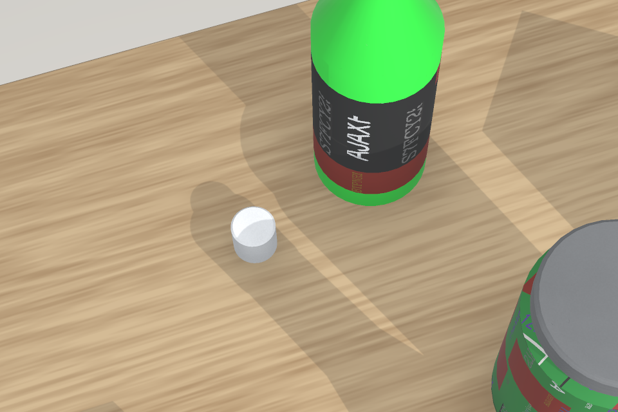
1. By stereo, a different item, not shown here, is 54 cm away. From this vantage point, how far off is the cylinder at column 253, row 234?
Roughly 65 cm from the viewpoint.
